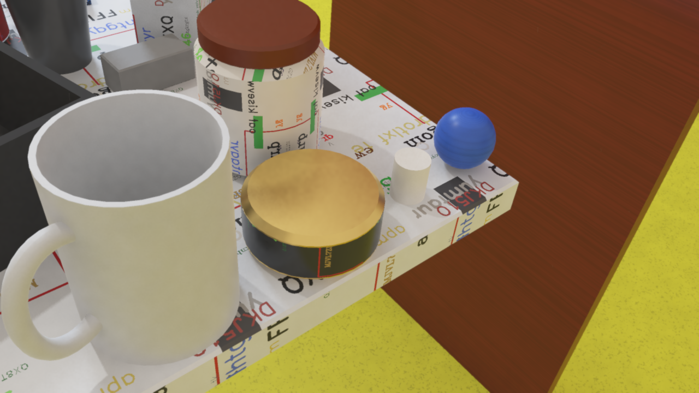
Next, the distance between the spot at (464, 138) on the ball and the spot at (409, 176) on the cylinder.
Approximately 50 mm.
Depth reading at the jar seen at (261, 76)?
Approximately 376 mm.
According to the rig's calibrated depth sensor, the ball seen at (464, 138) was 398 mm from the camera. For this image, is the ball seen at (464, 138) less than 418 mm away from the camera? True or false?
True.
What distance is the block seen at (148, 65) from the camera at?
Approximately 450 mm.
